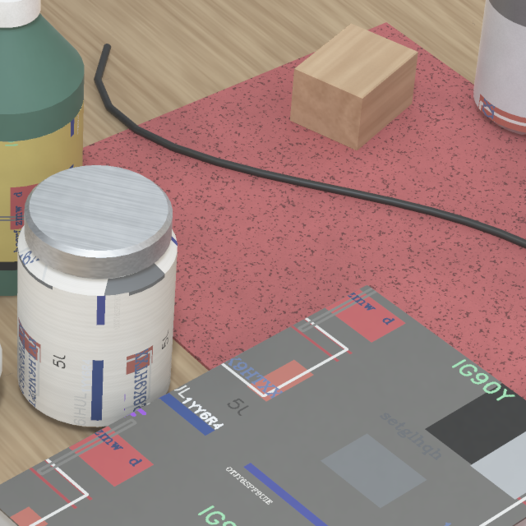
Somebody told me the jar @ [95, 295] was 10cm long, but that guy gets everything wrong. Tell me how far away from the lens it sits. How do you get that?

Real span ~ 11.2 cm
Edges: (97, 165), (97, 426)
Apparent span = 426 - 165 = 261 px
Focal length ~ 2630 px
Depth = focal length * real span / apparent span = 2630 * 11.2 / 261 = 112.9 cm
